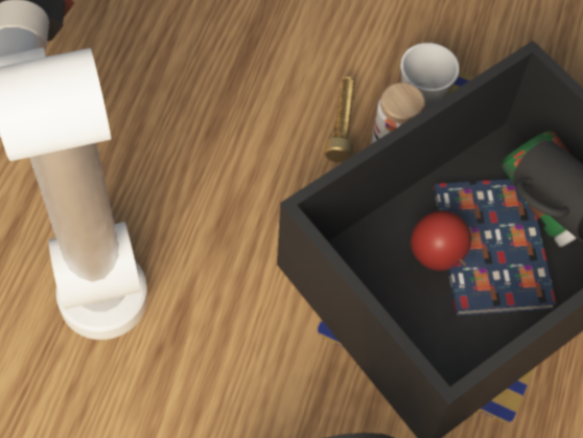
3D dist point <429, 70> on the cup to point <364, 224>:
0.25 m.
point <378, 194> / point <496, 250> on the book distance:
0.17 m.
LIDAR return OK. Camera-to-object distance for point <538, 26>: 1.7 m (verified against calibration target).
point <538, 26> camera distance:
1.7 m.
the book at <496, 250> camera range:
1.5 m.
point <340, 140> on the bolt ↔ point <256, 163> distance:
0.12 m.
